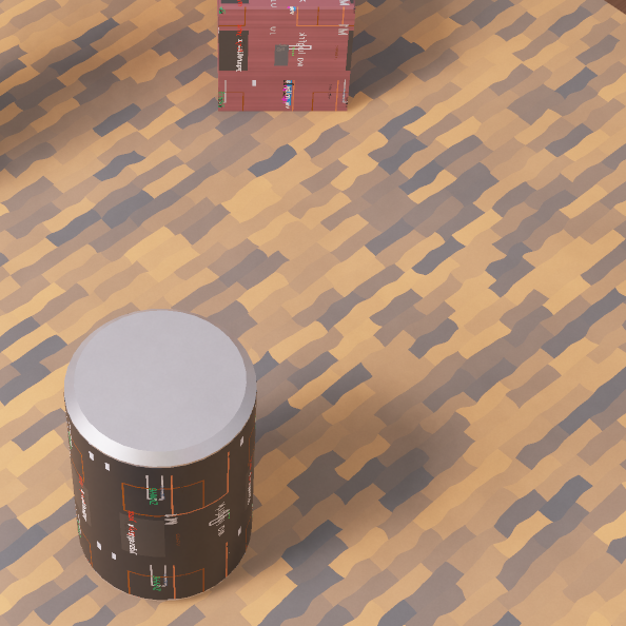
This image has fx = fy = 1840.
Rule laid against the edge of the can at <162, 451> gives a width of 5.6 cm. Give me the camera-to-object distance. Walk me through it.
True span ≈ 5.6 cm (from the question)
Opposite edges: (70, 454), (254, 454)
Span in the image = 254 - 70 = 184 px
Depth = focal length * true span / span in the image = 1840 * 5.6 / 184 = 56.0 cm
